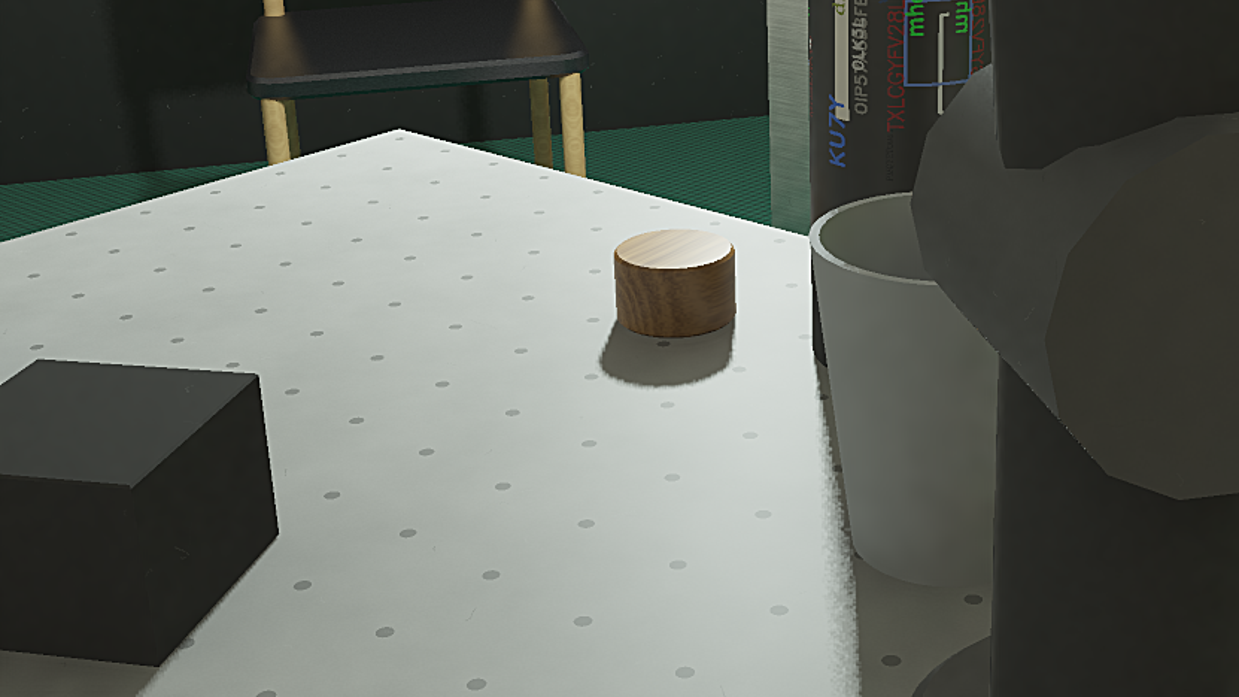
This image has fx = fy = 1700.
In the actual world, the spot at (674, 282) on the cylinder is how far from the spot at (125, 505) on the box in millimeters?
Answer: They're about 272 mm apart.
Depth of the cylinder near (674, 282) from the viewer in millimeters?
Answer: Depth: 695 mm.
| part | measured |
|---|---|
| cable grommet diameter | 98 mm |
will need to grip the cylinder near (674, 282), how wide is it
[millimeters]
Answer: 49 mm or so.
